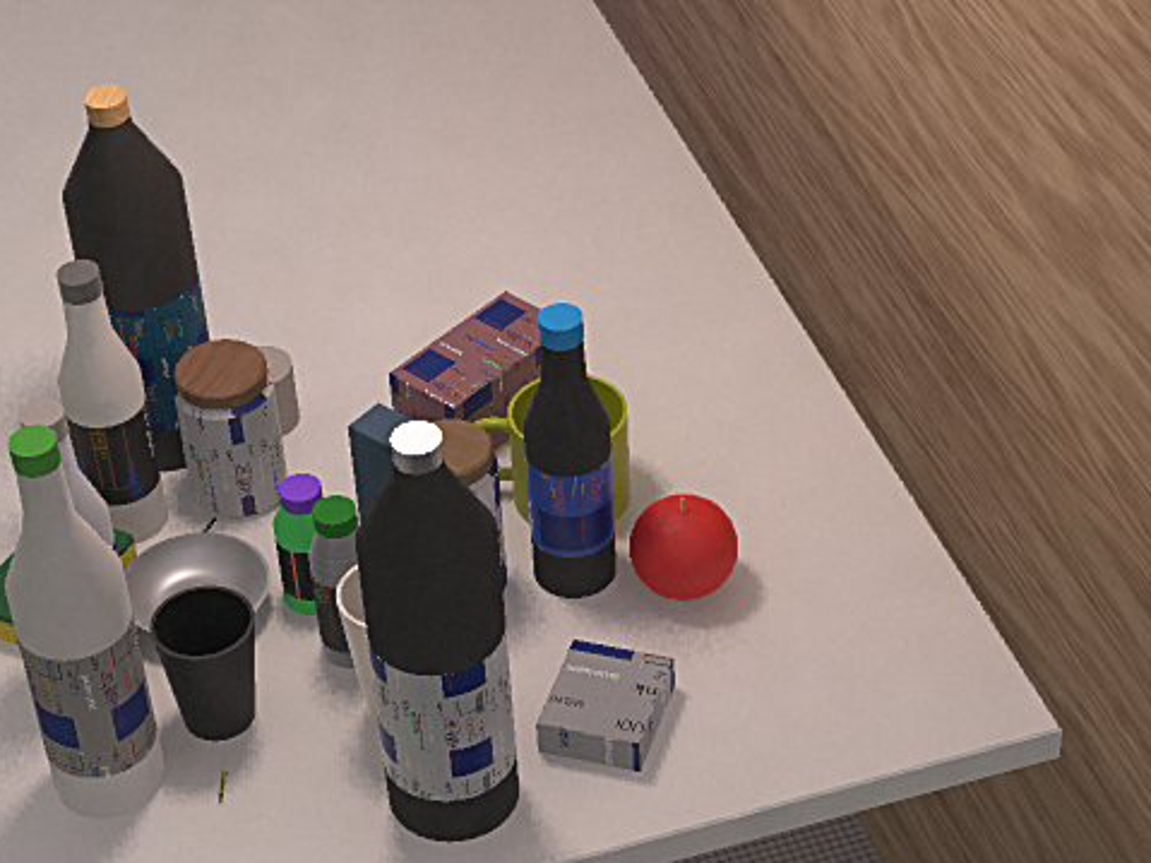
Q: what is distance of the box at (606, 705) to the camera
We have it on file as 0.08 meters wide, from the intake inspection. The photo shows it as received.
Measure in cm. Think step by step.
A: True size = 8.0 cm (from the question)
Endpoints: (552, 694), (663, 716)
Size in pixels = √((663 − 552)² + (716 − 694)²) = 113 px
Focal length ≈ 2740 px
Distance from the camera = focal length × true size / size in pixels = 2740 × 8.0 / 113 = 194.0 cm
